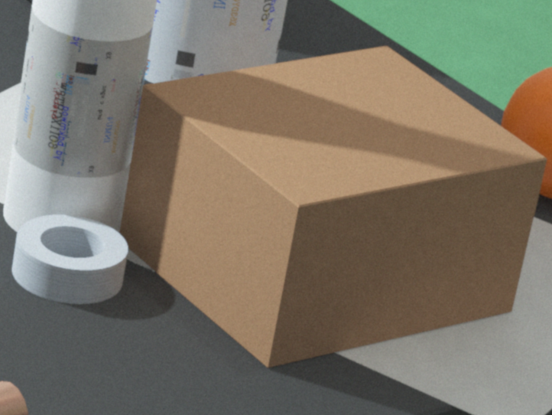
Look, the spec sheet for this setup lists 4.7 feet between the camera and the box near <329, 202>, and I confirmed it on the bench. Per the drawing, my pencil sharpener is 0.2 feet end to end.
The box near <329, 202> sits 4.7 feet from the camera.
